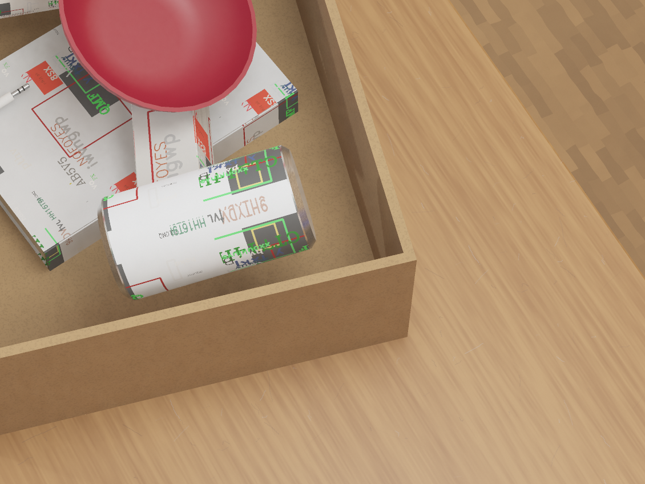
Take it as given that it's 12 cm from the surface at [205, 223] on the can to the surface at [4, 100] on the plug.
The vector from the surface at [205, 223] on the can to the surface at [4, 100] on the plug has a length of 12 cm.
